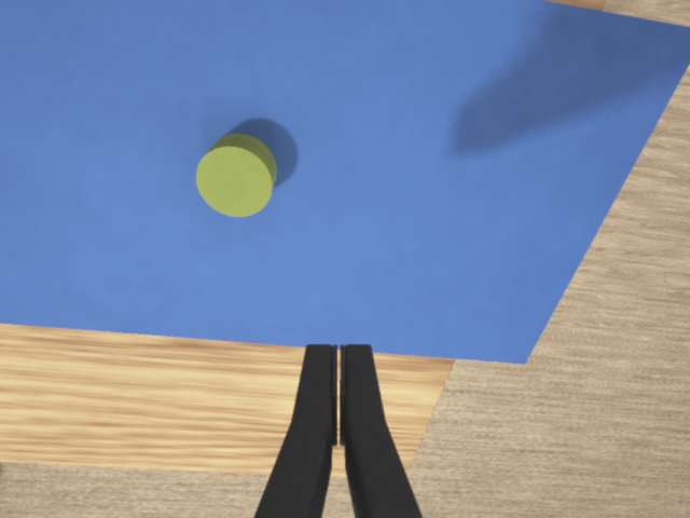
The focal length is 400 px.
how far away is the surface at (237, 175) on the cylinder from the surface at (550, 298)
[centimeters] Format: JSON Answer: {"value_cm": 21.6}
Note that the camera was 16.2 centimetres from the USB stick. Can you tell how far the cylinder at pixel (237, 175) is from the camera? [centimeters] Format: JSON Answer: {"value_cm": 19.5}
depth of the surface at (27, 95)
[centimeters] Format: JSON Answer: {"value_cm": 19.2}
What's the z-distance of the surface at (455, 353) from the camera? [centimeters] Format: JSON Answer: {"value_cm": 29.7}
